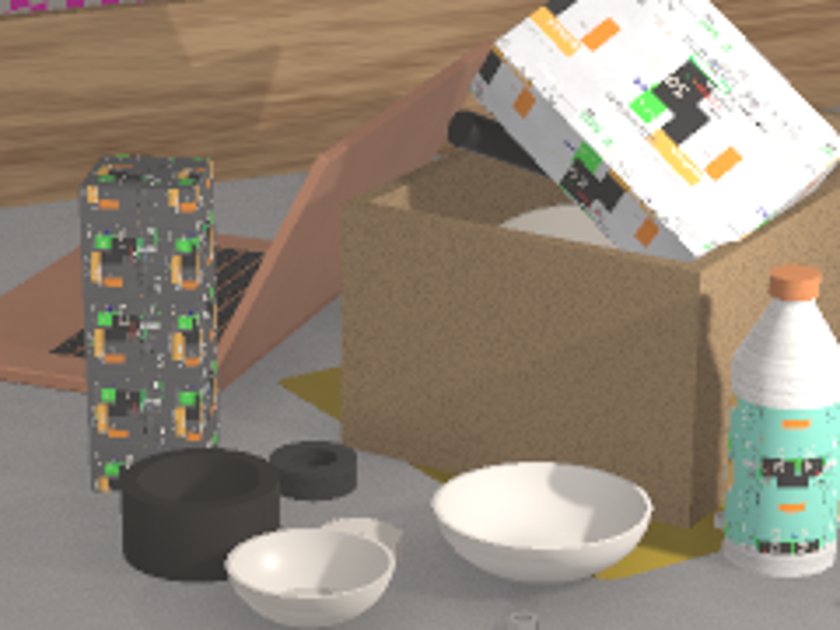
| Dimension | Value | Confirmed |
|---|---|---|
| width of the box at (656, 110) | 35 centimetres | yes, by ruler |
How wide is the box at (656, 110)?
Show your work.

Physical size = 35.0 cm (from the question)
So the width is 35.0 cm.
